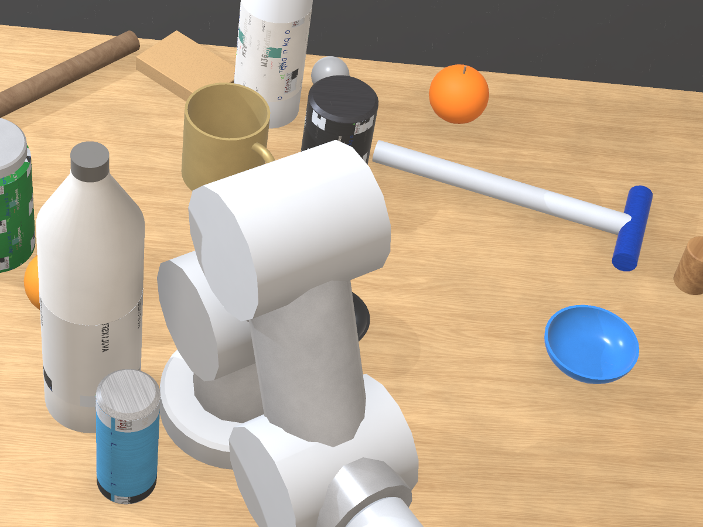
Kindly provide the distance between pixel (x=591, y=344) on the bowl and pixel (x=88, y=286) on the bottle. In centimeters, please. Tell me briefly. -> About 54 centimeters, straight-line.
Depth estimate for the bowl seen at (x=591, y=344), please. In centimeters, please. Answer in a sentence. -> The depth is 149 centimeters.
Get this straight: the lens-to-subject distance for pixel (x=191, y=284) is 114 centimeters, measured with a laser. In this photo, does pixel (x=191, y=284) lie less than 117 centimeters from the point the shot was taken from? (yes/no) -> Yes.
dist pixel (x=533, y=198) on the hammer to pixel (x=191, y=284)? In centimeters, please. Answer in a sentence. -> It comes to 49 centimeters.
